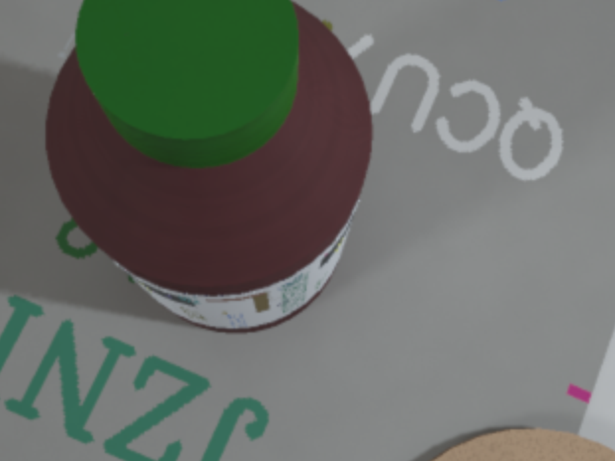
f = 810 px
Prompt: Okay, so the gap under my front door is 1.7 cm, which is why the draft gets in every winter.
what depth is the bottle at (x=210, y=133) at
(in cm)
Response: 11

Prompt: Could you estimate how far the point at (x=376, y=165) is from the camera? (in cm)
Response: 23.4

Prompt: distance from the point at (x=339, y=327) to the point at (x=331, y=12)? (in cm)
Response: 9.4

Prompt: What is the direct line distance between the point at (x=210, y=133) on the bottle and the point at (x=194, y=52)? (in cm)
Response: 1.2

